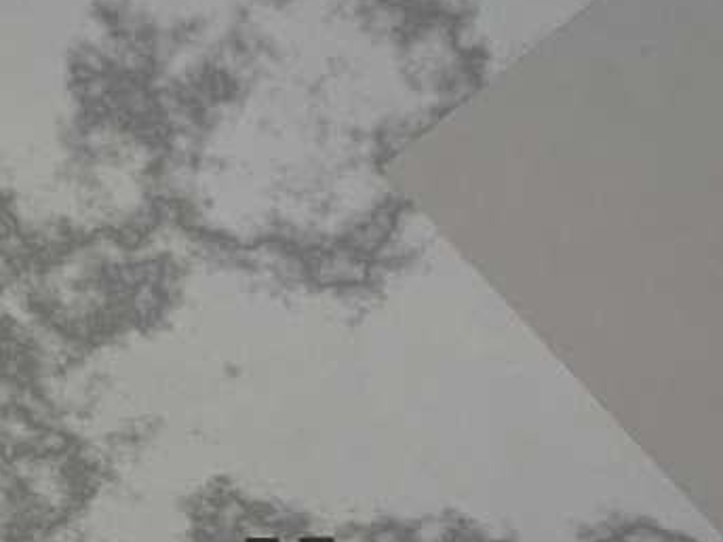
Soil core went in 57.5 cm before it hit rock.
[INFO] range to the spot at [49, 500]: 21.2 cm.
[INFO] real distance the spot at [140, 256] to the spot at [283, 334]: 2.8 cm.
